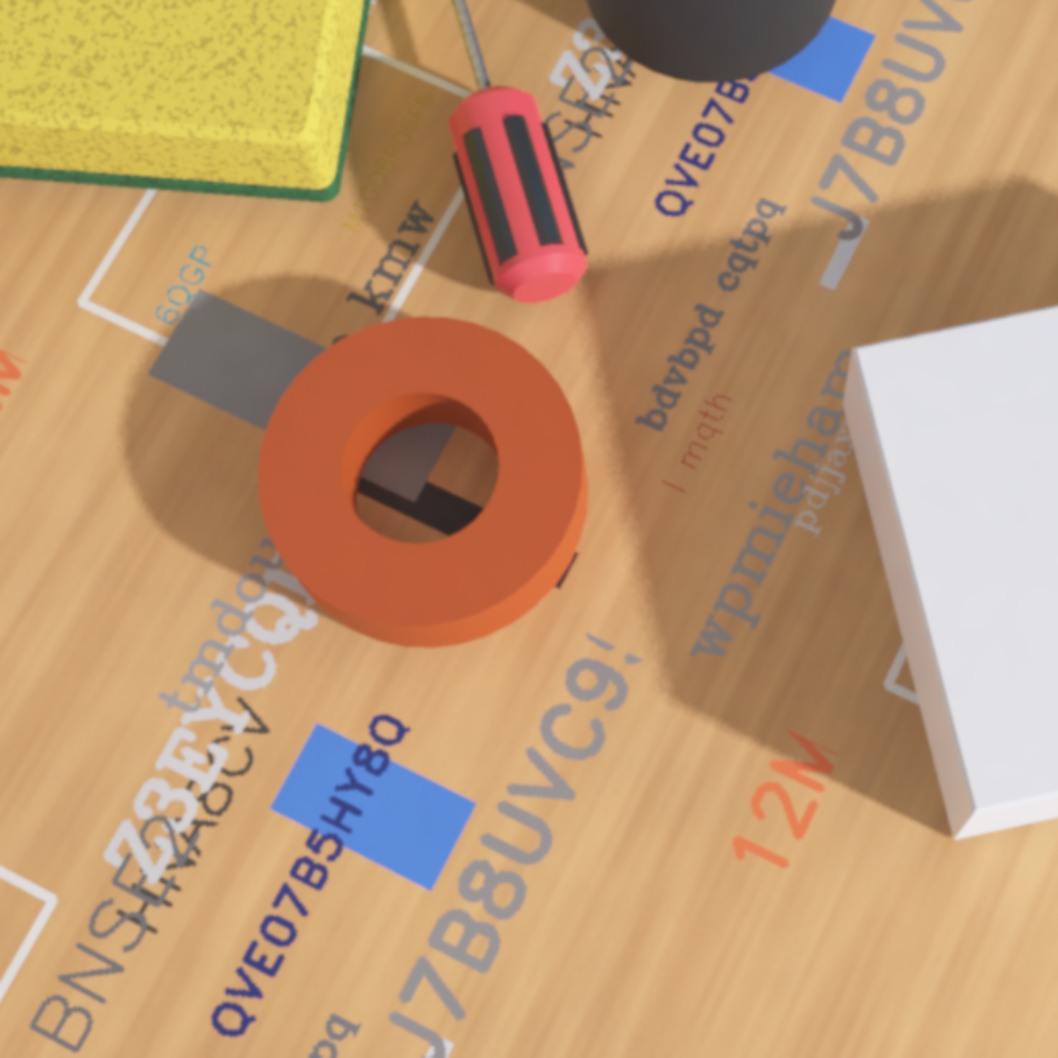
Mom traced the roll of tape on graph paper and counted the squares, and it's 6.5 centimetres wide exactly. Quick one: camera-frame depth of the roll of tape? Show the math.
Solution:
Physical size ≈ 6.5 cm (as stated)
Edge pixels: (298, 577), (557, 383)
Size in the image = sqrt((557 - 298)^2 + (577 - 383)^2) = 324 px
Focal length ≈ 2080 px
Depth = focal length * physical size / size in the image = 2080 * 6.5 / 324 = 41.7 cm
